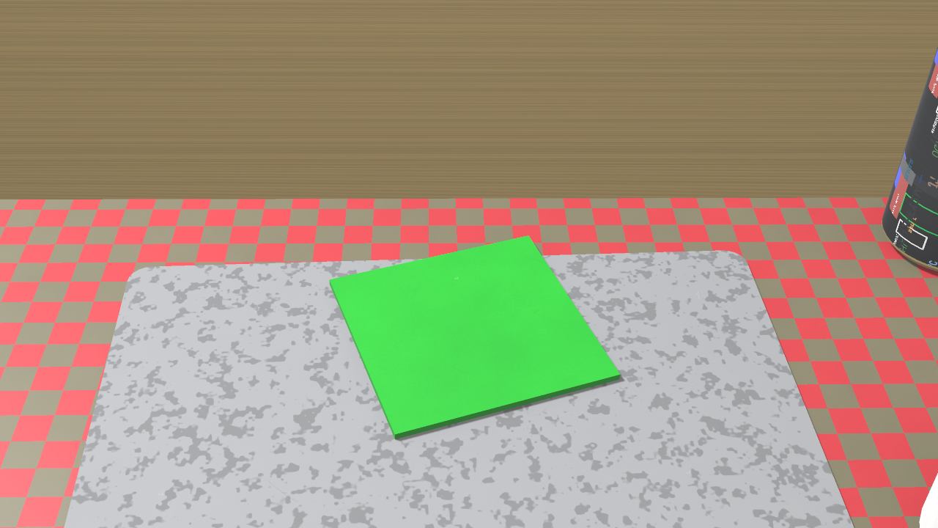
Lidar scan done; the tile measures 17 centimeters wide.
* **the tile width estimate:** 17 centimeters
